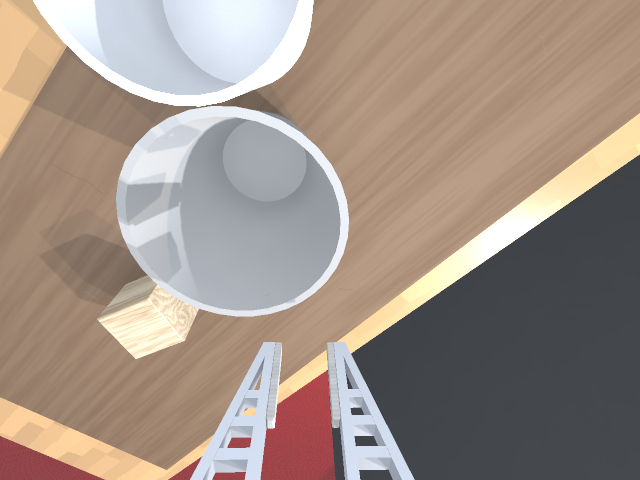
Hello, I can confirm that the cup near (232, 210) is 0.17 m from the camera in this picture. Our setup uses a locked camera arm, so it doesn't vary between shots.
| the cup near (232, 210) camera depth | 0.17 m |
